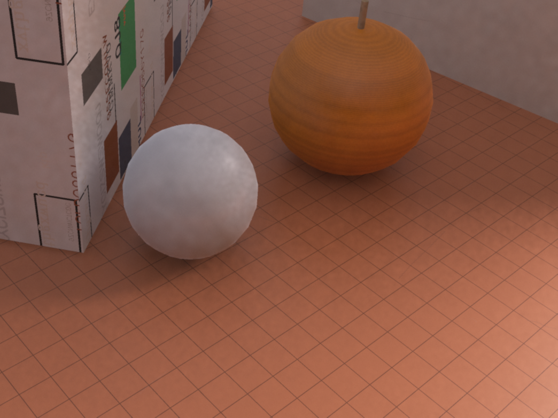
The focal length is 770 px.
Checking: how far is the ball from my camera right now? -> approximately 22.5 centimeters
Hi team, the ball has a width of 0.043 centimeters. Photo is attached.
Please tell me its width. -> That 0.043 centimeters doesn't fit this picture. I'd estimate 4.1 centimeters.
